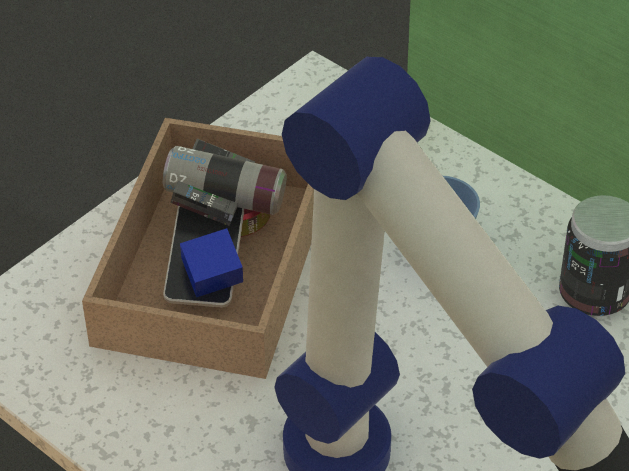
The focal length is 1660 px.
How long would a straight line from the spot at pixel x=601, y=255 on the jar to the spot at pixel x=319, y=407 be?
0.38 m
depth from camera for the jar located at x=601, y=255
1.77 m
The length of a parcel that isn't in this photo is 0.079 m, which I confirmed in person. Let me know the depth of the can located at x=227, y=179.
1.86 m
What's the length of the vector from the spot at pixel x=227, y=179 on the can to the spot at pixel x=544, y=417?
0.67 m
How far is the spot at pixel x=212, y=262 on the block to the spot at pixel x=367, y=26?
1.94 m
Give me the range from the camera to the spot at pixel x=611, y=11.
2.07 m
